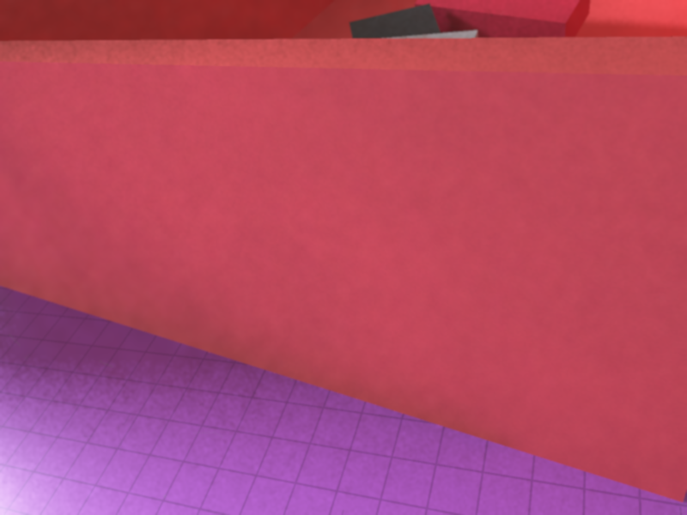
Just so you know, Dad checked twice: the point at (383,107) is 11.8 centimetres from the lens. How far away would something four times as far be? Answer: 47.2 centimetres
